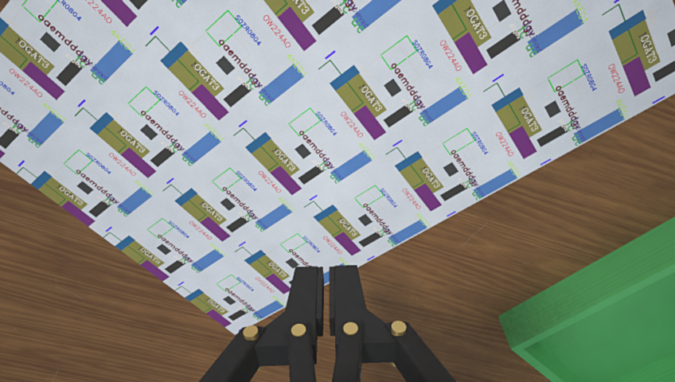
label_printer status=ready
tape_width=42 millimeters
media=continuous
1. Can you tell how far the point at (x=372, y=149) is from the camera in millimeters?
208 millimeters, roughly.
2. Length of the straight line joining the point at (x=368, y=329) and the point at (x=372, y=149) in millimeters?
They're about 101 millimeters apart.
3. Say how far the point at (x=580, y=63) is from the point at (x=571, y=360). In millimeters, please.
roughly 217 millimeters
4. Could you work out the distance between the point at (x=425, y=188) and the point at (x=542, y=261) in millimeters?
Close to 92 millimeters.
